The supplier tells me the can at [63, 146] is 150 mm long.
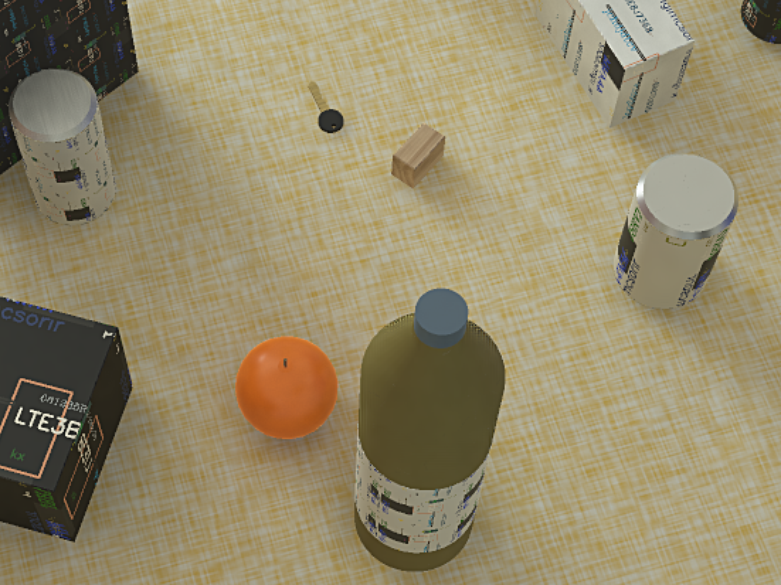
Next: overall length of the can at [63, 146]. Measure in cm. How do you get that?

Actual size = 15.0 cm (as stated)
No estimate is needed, so the answer is 15.0 cm.
